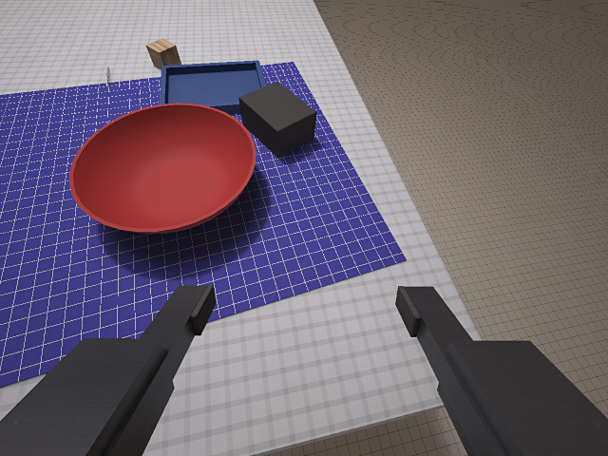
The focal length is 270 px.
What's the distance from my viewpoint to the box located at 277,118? 0.299 metres
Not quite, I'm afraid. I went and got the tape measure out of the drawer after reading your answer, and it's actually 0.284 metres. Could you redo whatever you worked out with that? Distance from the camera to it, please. 0.284 metres
